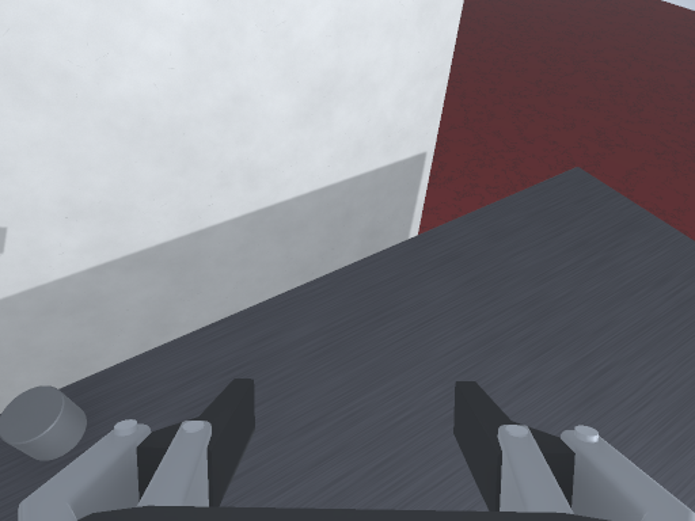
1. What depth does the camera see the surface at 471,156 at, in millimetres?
Around 2023 mm
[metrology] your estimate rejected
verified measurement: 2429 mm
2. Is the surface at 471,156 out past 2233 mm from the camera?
Yes
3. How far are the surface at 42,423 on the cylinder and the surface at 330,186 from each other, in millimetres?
Around 499 mm
